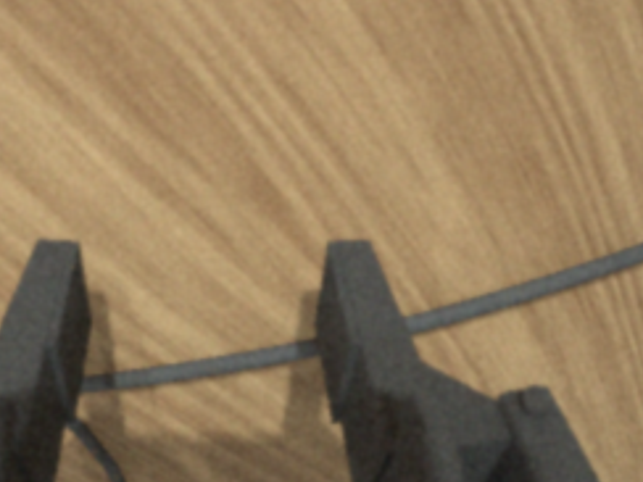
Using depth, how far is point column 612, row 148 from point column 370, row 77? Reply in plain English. Straight-line distance, point column 612, row 148 to point column 370, row 77: 54 mm.
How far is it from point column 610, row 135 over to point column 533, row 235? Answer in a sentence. The vector from point column 610, row 135 to point column 533, row 235 has a length of 26 mm.
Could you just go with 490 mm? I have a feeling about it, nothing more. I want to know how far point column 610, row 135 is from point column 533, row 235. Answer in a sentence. A straight line from point column 610, row 135 to point column 533, row 235 would be 26 mm long.
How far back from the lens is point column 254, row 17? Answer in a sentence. The distance between the lens and point column 254, row 17 is 89 mm.
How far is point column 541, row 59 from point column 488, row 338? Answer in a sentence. A straight line from point column 541, row 59 to point column 488, row 338 would be 71 mm long.
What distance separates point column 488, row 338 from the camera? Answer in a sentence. Point column 488, row 338 has a depth from the camera of 148 mm.
